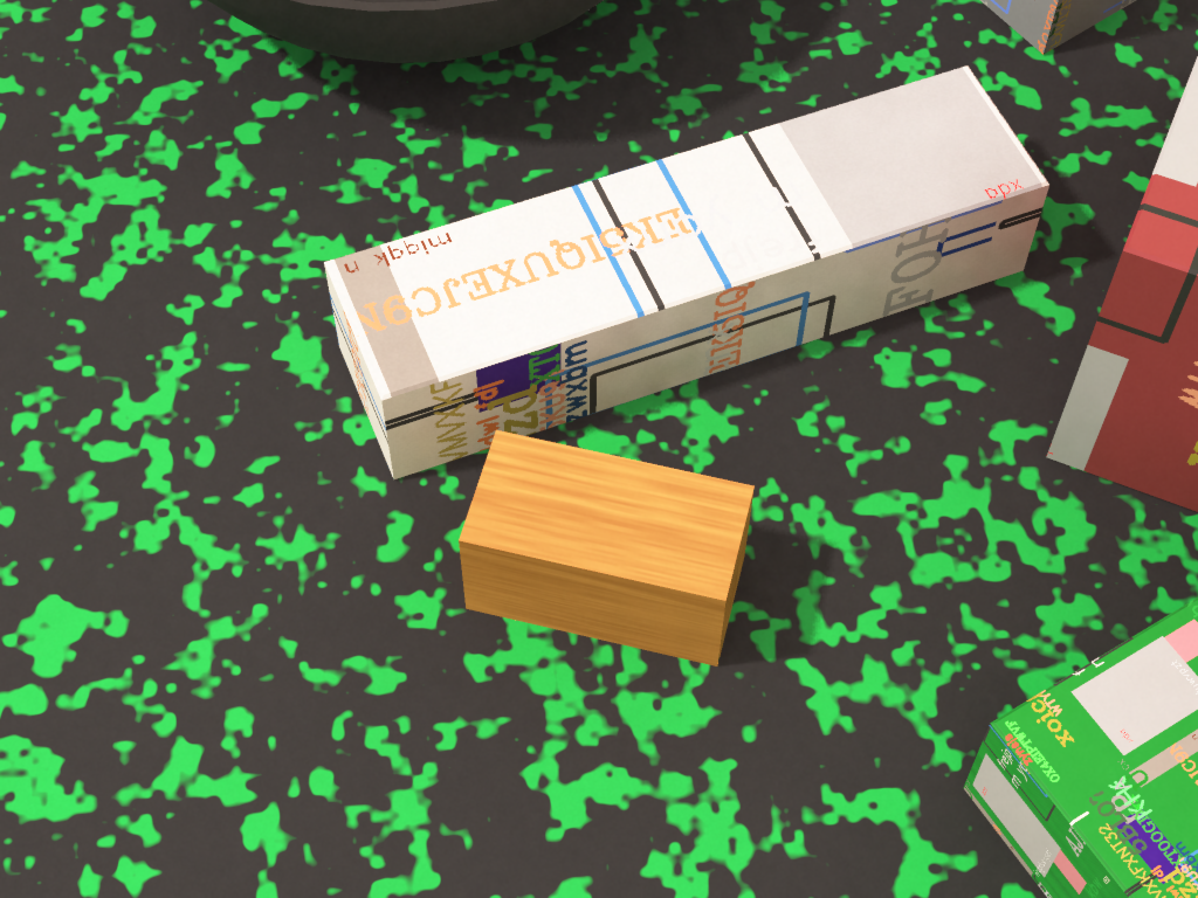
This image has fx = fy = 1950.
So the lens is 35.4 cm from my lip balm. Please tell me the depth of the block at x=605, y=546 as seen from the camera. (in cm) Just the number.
44.3
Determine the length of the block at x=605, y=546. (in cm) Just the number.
6.3
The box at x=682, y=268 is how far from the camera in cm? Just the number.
48
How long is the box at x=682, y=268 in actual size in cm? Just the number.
18.2
